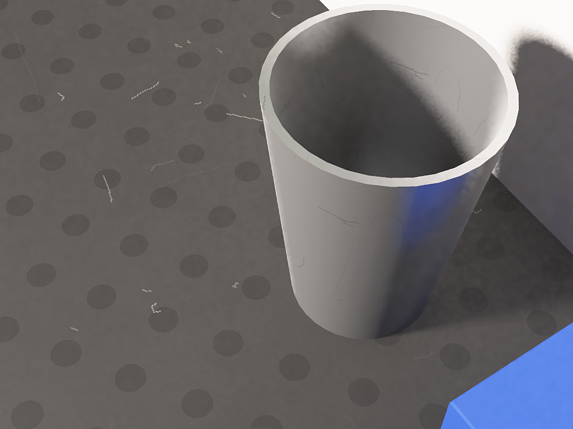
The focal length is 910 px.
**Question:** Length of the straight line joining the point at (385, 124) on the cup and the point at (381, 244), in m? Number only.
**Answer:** 0.064

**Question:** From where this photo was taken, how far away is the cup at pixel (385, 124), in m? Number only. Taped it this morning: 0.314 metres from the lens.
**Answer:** 0.314

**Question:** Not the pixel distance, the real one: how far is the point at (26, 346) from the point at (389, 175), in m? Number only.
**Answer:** 0.142

